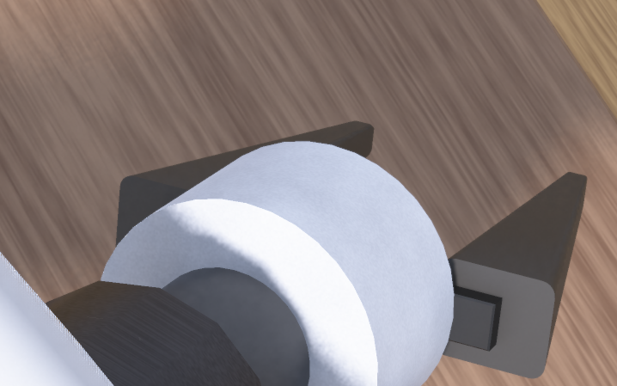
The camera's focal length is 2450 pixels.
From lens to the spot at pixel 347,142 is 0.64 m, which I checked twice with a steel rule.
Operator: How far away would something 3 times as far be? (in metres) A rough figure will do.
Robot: 1.92 m.
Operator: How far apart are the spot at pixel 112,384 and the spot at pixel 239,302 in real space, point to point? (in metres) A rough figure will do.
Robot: ~0.07 m.
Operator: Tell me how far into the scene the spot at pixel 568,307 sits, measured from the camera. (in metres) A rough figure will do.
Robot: ~0.83 m.
